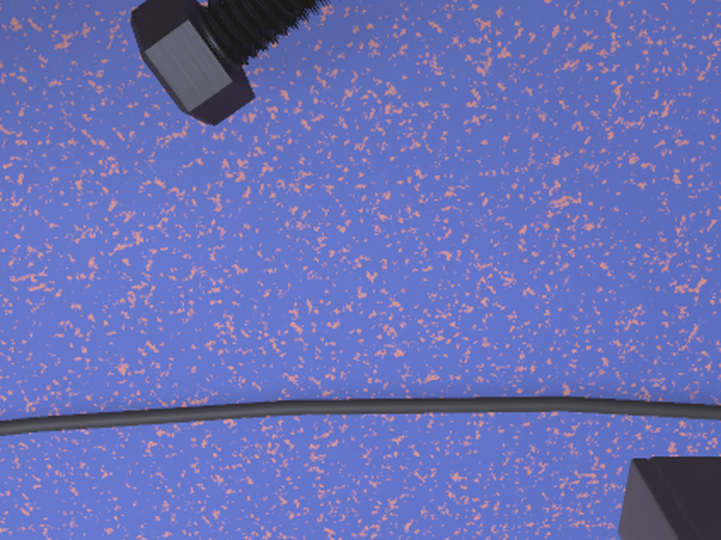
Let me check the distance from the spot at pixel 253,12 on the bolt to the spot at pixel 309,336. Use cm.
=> 8.4
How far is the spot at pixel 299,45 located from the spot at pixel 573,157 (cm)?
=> 6.8
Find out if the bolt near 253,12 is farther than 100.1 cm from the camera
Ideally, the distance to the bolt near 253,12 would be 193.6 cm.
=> Nope
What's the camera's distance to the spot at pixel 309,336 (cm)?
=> 24.2
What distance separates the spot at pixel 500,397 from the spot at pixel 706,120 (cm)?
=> 8.2
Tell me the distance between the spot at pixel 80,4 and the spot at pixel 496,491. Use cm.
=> 16.1
